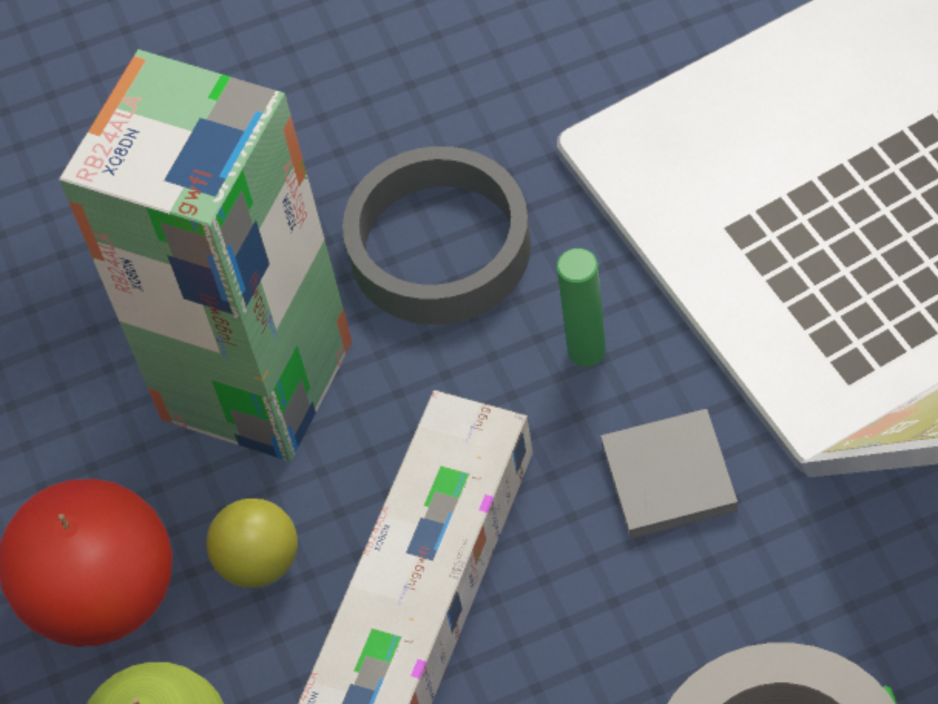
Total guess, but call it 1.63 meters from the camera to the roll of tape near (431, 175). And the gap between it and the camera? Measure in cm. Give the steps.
Real span ≈ 9.0 cm
Opposite edges: (347, 250), (527, 220)
Span in the image = √((527 − 347)² + (250 − 220)²) = 182 px
Focal length ≈ 2430 px
Depth = focal length × real span ÷ span in the image = 2430 × 9.0 ÷ 182 = 120.2 cm
